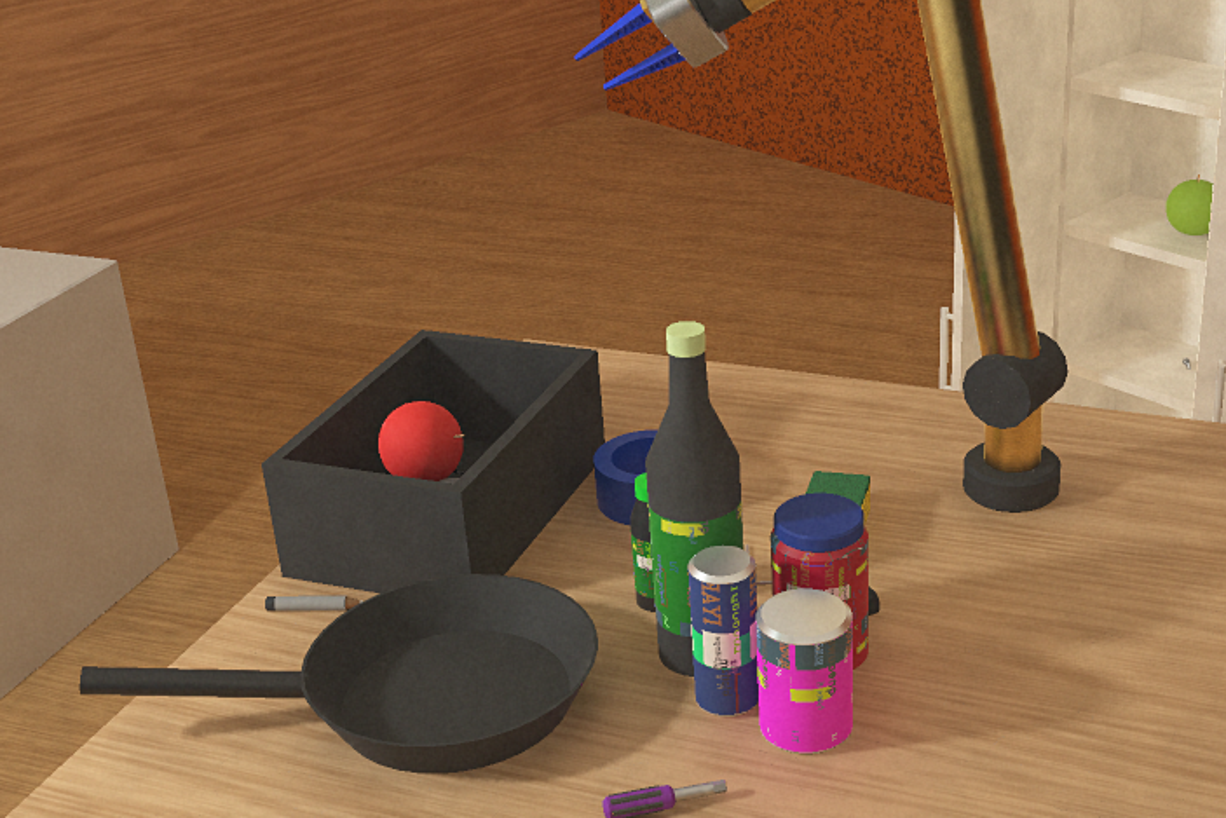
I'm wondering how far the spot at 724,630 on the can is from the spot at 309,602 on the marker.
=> 42 cm.
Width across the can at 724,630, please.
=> 5 cm.
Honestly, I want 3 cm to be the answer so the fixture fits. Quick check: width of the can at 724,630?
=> 5 cm.
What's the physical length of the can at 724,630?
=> 14 cm.
